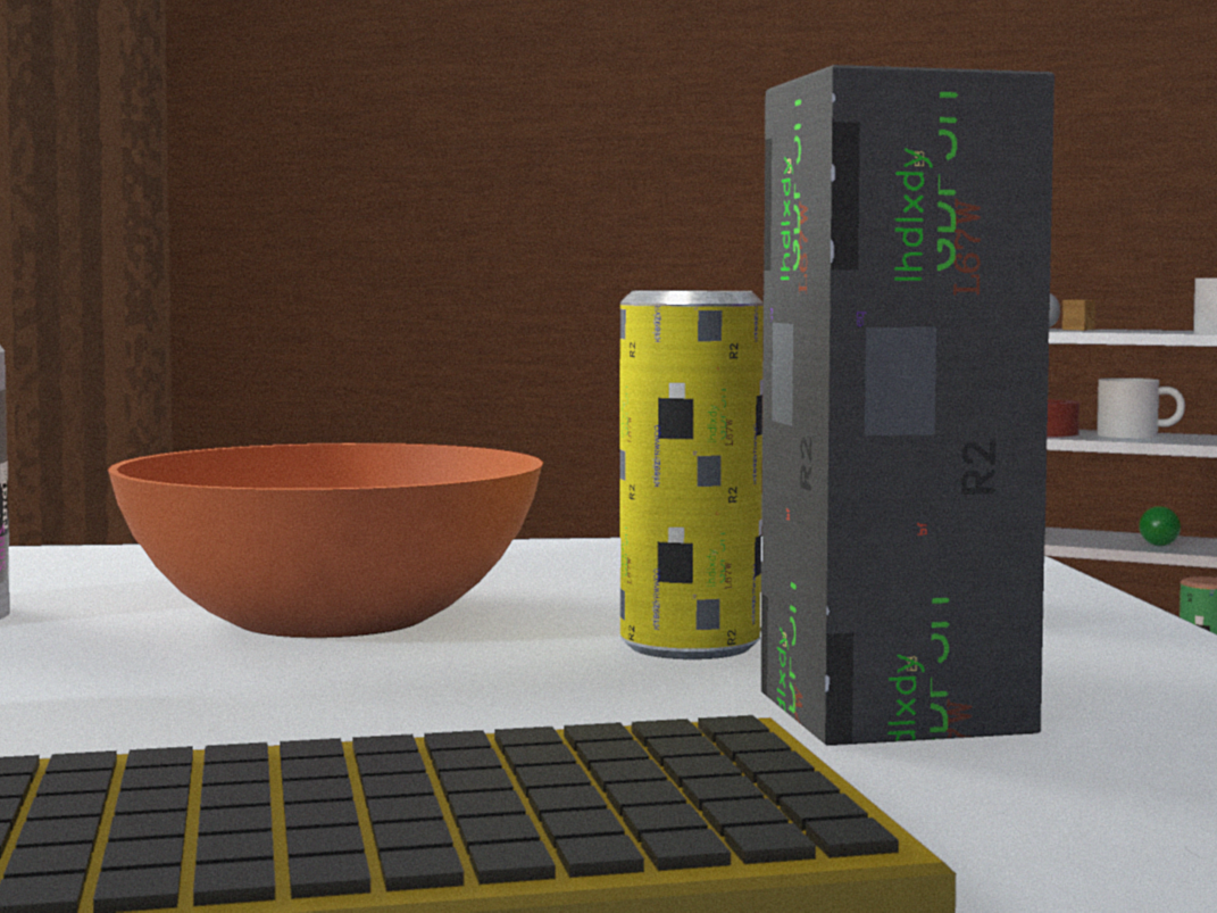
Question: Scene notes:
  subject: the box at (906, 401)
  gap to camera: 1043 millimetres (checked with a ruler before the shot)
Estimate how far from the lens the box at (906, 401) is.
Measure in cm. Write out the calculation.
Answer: Depth ≈ 104.3 cm (from the question)
There's nothing to calculate: the depth is 104.3 cm.
